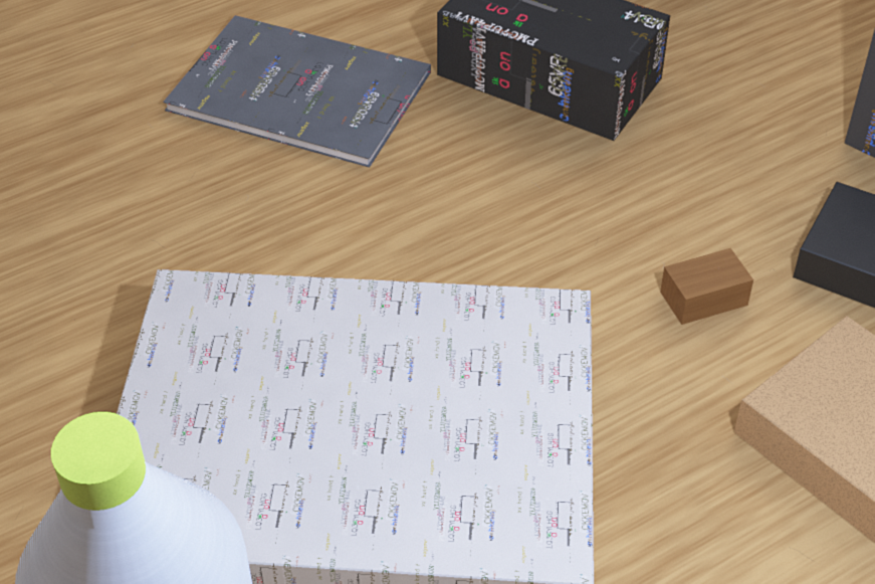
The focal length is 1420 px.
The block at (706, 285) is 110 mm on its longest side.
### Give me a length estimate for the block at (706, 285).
110 mm

